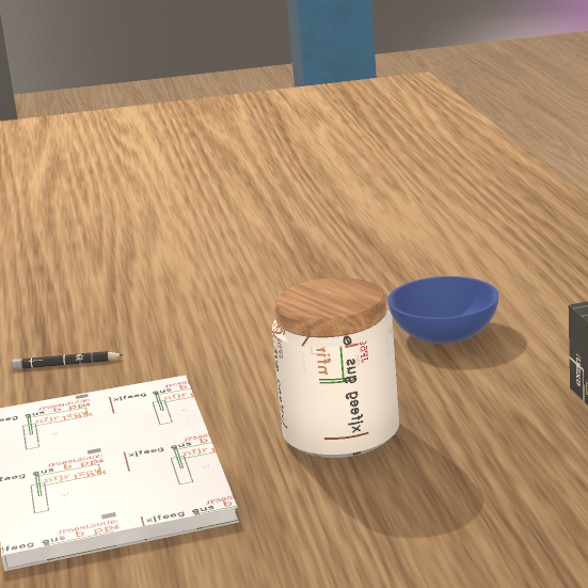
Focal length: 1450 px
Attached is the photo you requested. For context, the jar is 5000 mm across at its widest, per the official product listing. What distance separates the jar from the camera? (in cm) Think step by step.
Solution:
5000 mm can't be right, so I'll go by the picture.
Actual span ≈ 8.5 cm
Opposite edges: (277, 372), (394, 363)
Span in pixels = √((394 − 277)² + (372 − 363)²) = 117 px
Depth = focal length × actual span ÷ span in pixels = 1450 × 8.5 ÷ 117 = 105.3 cm
